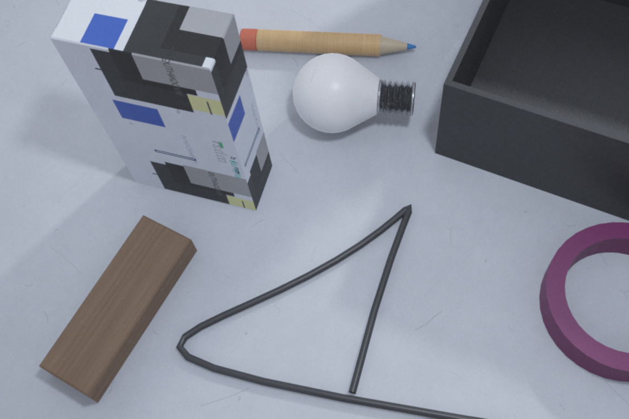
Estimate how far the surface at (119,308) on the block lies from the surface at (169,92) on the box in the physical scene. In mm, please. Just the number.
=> 159
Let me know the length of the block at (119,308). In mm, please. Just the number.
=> 123
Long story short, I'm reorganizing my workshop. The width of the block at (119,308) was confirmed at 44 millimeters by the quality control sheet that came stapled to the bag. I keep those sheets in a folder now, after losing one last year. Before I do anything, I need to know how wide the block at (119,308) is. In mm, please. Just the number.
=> 44
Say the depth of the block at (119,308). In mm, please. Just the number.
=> 504
